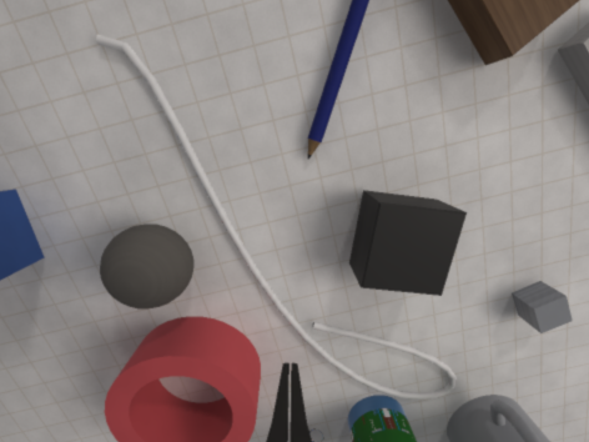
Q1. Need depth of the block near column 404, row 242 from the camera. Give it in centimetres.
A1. 19.4 cm

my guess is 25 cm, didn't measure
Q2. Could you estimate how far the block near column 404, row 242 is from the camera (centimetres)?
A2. 19.4 cm

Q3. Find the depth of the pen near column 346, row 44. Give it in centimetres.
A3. 19.3 cm

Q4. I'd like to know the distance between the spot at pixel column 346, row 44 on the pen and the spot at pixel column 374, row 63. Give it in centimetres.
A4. 2.5 cm

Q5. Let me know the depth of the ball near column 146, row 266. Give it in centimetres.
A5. 18.4 cm

